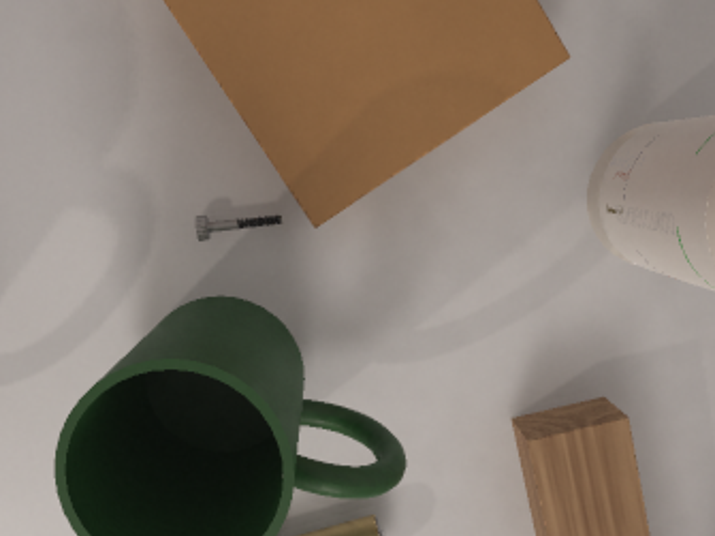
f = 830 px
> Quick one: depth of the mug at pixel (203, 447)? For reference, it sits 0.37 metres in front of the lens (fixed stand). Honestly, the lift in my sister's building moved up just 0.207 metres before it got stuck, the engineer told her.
0.37 metres
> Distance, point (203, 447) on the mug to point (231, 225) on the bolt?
0.102 metres
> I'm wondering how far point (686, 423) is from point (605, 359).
0.05 metres
